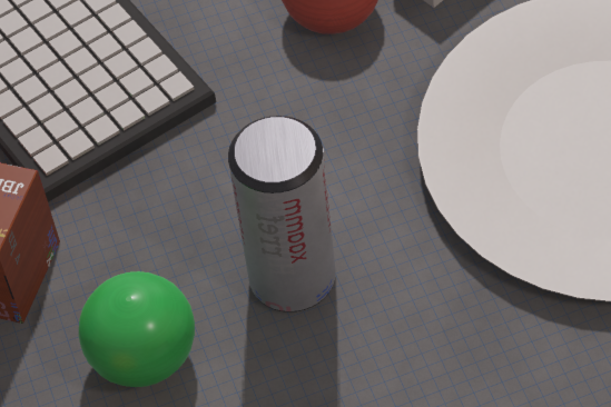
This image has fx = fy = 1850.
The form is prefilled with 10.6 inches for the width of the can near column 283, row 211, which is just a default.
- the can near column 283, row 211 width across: 2.1 inches
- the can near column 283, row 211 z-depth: 40.6 inches
